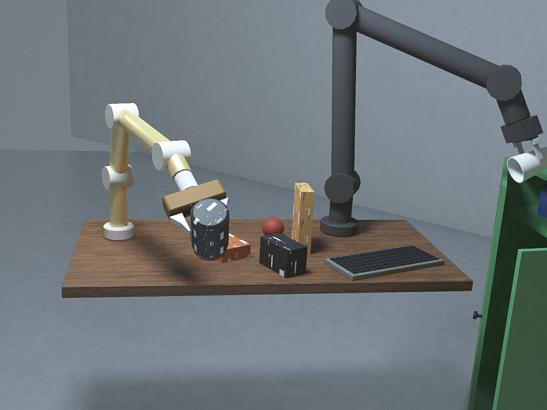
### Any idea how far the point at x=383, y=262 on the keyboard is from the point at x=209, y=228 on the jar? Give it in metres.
0.59

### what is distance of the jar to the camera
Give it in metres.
1.39

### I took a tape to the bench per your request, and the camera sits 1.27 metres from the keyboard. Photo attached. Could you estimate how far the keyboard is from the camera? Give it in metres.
1.27

